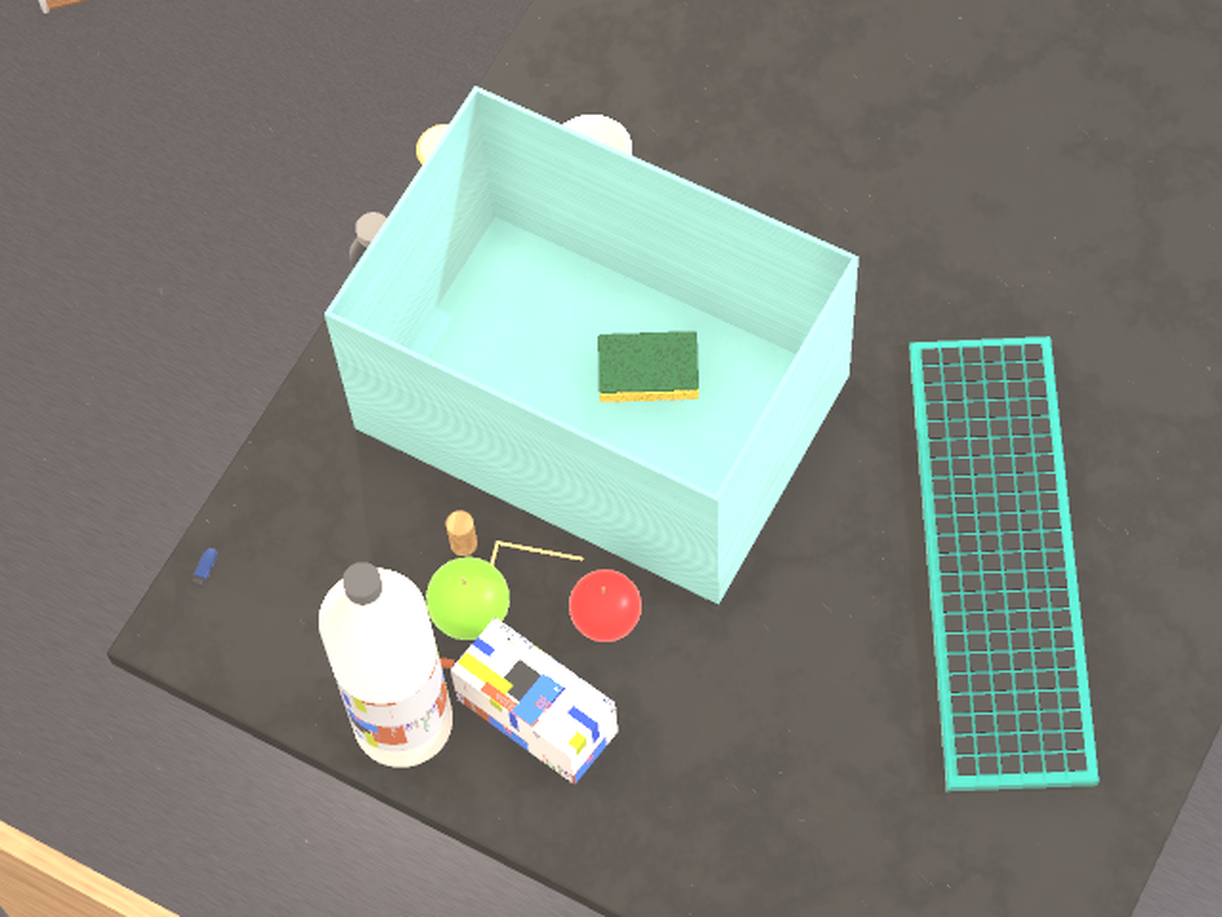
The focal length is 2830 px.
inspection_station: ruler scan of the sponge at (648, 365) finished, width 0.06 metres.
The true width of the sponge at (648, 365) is 0.06 metres.
